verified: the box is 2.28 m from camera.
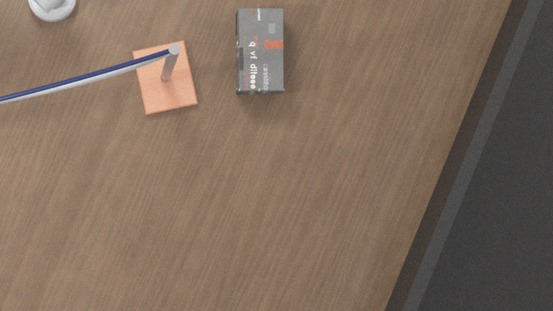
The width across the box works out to 0.05 m.
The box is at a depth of 2.28 m.
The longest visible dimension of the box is 0.1 m.
